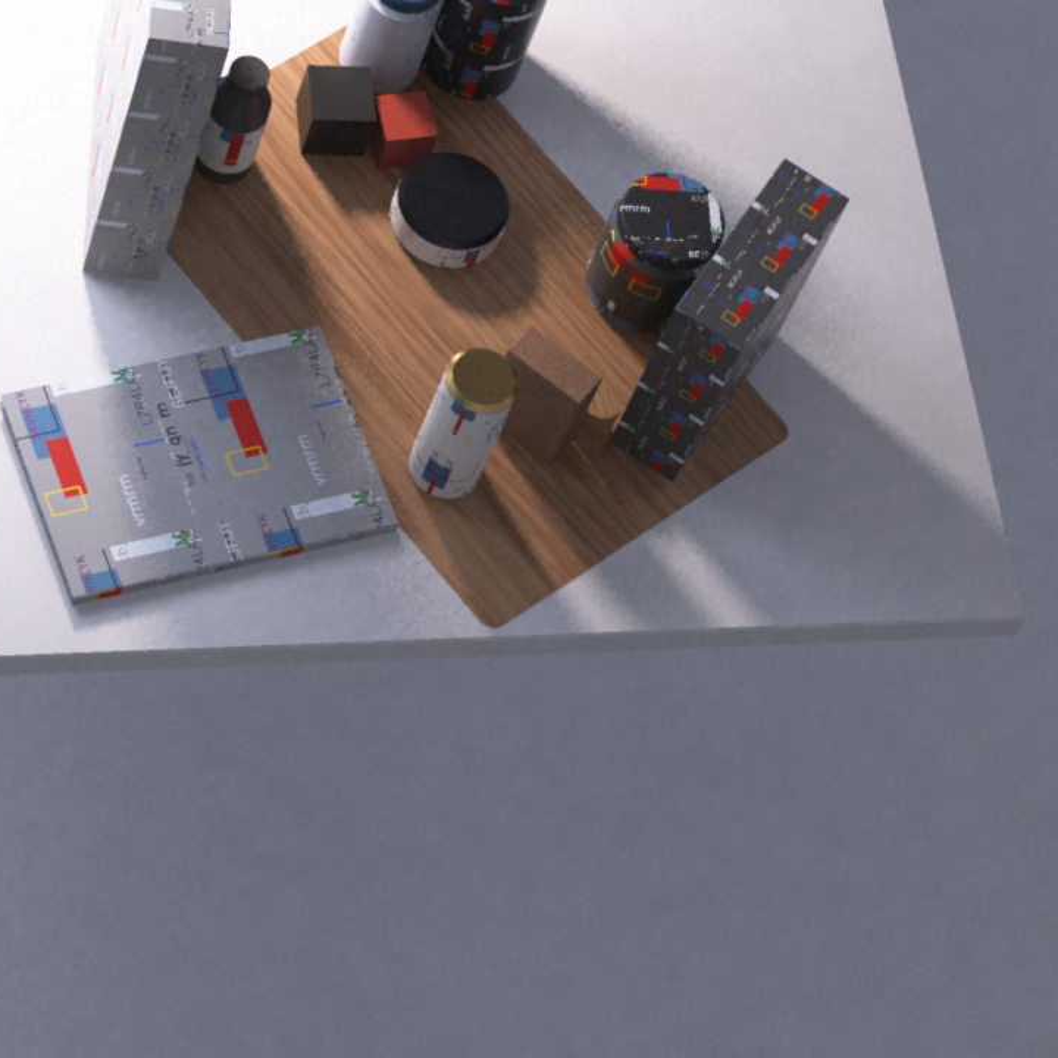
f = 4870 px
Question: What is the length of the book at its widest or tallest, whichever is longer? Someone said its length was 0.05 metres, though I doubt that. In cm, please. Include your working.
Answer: Depth ≈ 349.1 cm
Edges: (35, 500), (358, 426)
Apparent size = √((358 - 35)² + (500 - 426)²) = 331 px
Actual size = depth · apparent size / focal length = 349.1 · 331 / 4870 = 23.7 cm
